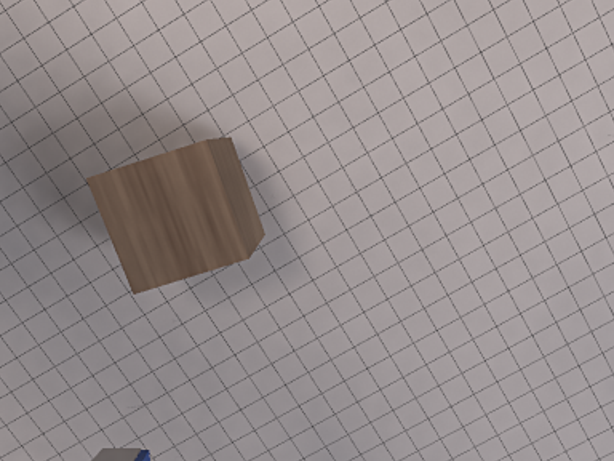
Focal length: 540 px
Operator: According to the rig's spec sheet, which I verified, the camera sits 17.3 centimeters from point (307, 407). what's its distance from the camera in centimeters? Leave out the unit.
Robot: 17.3
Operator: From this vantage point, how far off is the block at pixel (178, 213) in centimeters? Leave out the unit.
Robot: 13.3
